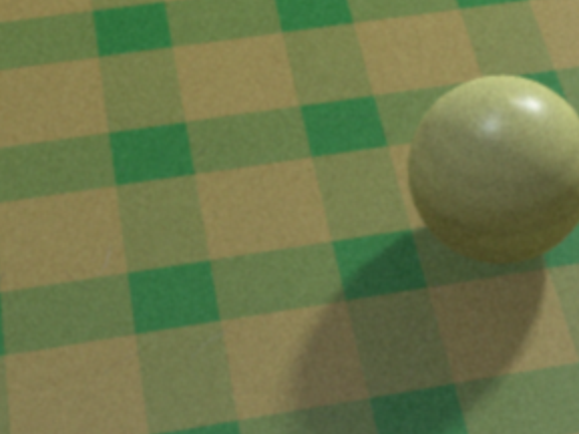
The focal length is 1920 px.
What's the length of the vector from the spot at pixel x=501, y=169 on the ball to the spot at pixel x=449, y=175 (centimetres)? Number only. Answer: 1.1
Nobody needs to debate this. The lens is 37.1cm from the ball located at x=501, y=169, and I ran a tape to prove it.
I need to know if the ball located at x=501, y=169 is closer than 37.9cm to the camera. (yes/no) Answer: Yes
